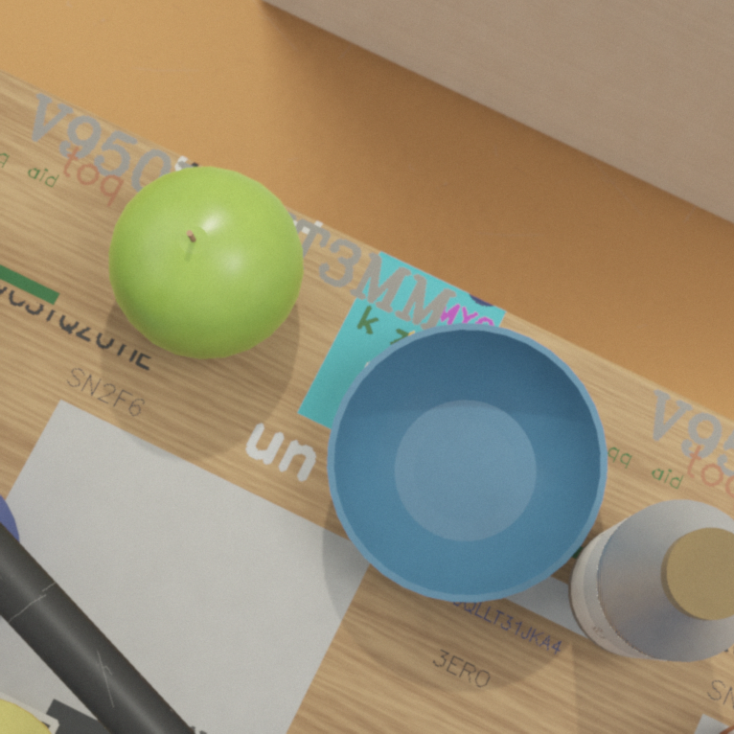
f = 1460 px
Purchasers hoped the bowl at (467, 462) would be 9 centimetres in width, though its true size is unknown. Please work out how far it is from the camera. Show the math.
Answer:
True span ≈ 12.0 cm
Edges: (334, 506), (599, 418)
Span in pixels = √((599 − 334)² + (506 − 418)²) = 279 px
Depth = focal length × true span / span in pixels = 1460 × 12.0 / 279 = 62.8 cm
